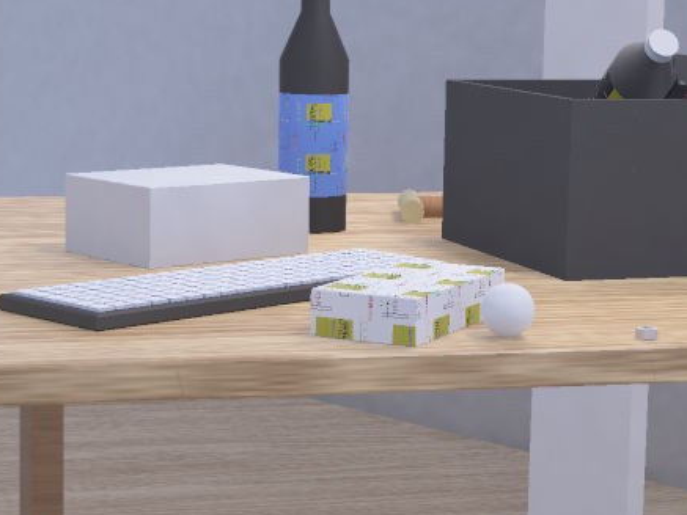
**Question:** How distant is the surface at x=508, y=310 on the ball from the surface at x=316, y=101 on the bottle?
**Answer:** about 0.65 metres

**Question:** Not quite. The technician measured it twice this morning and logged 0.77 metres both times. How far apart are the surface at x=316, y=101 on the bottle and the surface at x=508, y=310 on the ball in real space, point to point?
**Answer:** 0.77 metres

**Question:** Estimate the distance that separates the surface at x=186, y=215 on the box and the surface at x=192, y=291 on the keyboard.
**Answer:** about 0.3 metres

